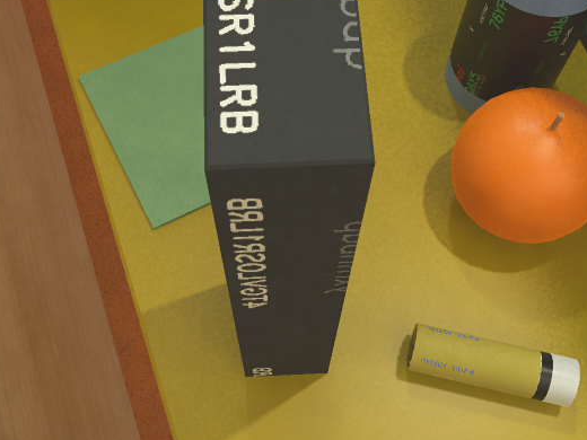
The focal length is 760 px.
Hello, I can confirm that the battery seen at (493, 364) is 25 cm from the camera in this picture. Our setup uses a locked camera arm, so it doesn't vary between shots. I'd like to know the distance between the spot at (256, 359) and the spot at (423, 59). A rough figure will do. It comes to 15 cm.
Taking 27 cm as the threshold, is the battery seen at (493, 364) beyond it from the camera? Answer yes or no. No
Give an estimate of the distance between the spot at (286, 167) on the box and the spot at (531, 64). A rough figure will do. 18 cm
